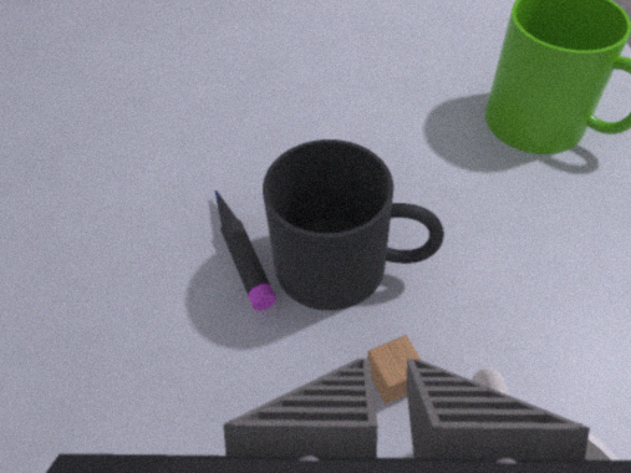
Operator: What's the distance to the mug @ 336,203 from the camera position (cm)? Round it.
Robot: Approximately 44 centimetres.
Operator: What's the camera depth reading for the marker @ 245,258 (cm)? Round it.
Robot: Approximately 42 centimetres.
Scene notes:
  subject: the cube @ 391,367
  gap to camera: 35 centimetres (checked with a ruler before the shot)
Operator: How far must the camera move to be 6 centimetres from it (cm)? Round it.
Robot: 29 centimetres.
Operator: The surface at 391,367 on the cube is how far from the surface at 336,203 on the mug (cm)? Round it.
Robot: Approximately 14 centimetres.
